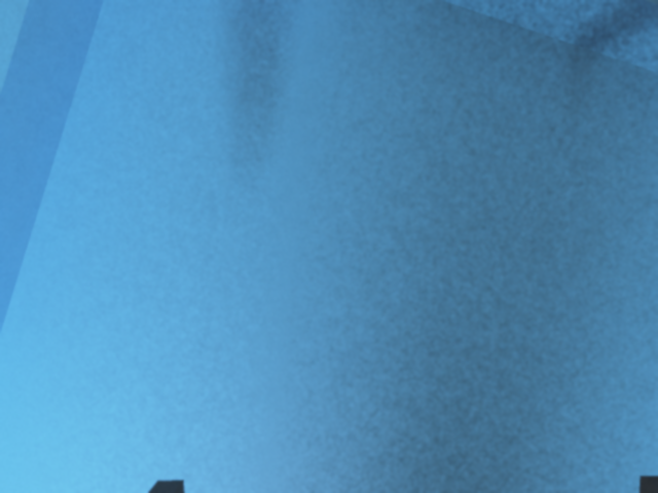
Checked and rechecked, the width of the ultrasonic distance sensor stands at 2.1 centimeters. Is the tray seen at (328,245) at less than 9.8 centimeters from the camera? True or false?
false
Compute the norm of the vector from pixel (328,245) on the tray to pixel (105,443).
~8 centimeters
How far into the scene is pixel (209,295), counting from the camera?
~12.6 centimeters
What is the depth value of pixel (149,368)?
~12.6 centimeters
